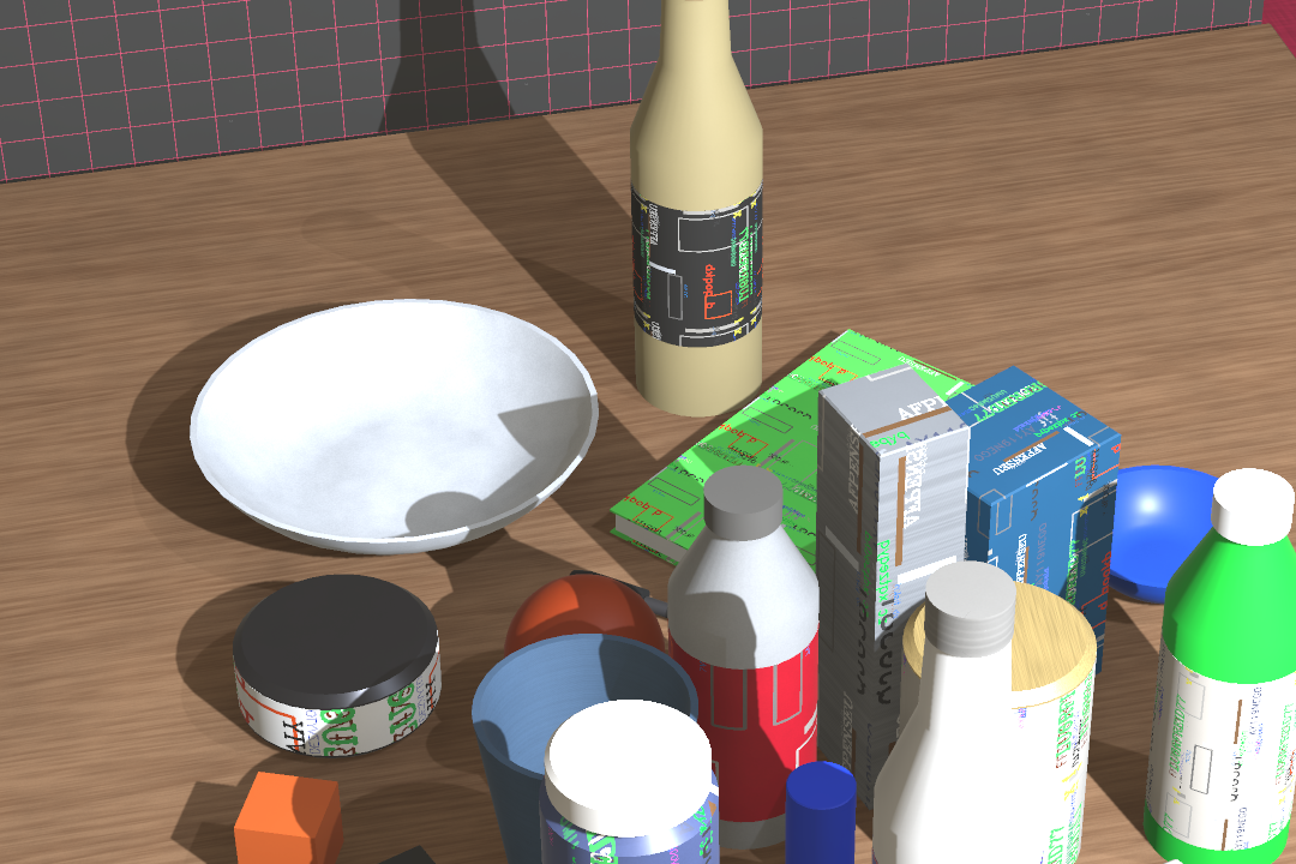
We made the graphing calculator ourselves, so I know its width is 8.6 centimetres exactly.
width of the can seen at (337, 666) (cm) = 8.3
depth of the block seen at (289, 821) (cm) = 130.2
